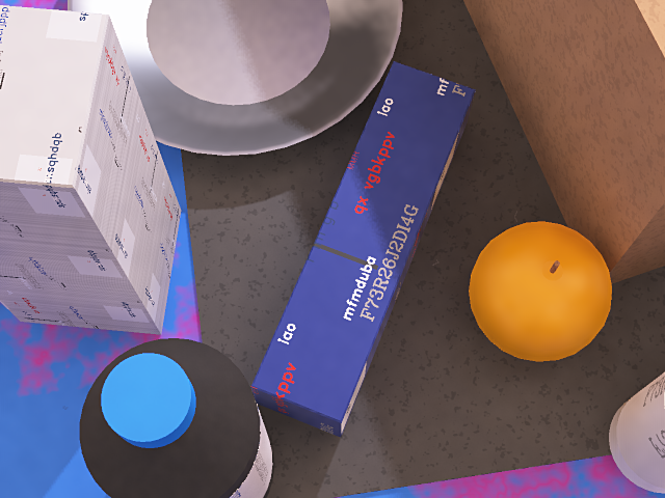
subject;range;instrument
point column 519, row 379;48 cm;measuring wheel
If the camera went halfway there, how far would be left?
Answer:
24 cm
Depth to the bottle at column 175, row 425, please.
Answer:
Roughly 31.8 cm
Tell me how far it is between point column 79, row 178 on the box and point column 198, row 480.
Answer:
Roughly 10.9 cm
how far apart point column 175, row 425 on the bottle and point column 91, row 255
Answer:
Roughly 9.5 cm
